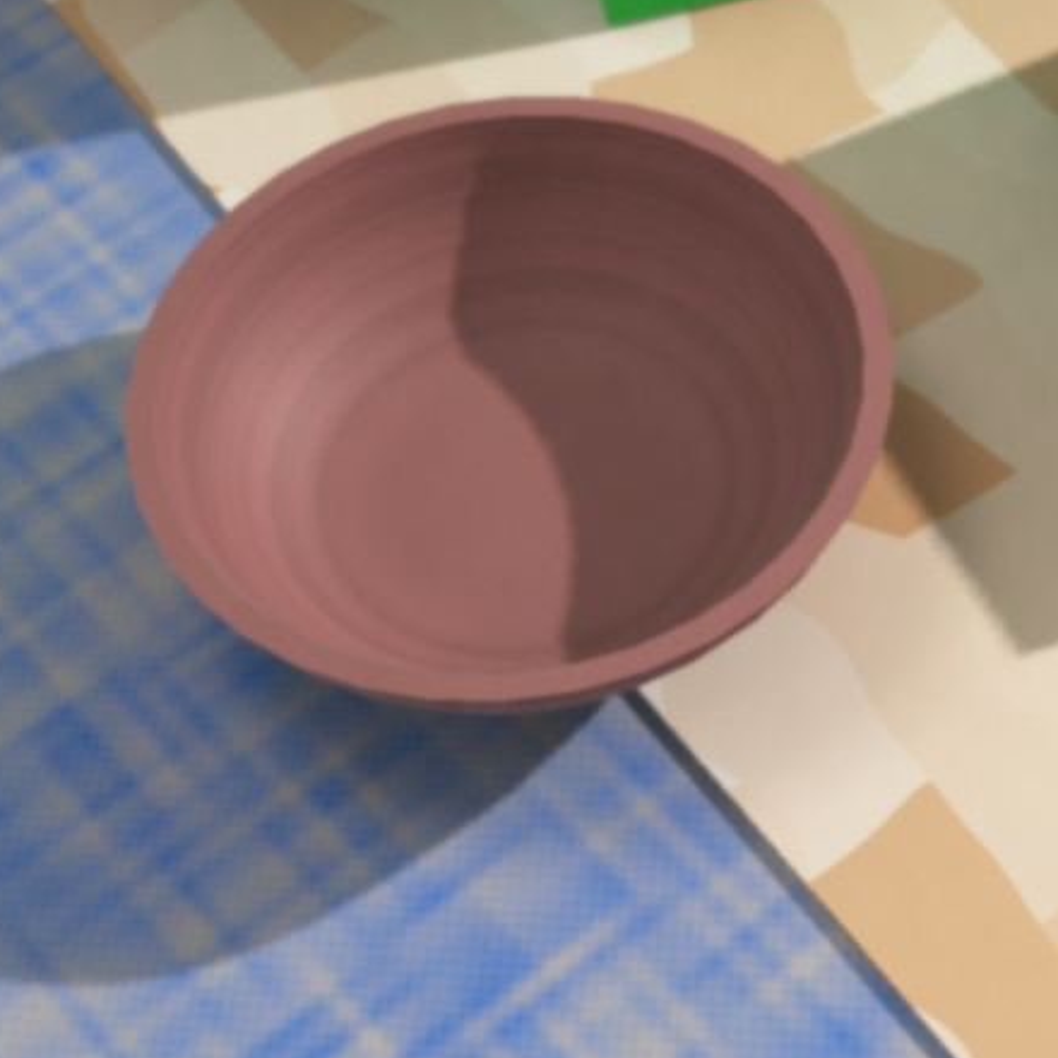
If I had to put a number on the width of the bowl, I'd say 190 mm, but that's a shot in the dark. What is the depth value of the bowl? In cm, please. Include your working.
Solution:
Real size ≈ 7.9 cm
Edges: (126, 405), (890, 405)
Size in pixels = 890 - 126 = 764 px
Focal length ≈ 2950 px
Distance from the camera = focal length · real size / size in pixels = 2950 · 7.9 / 764 = 30.5 cm
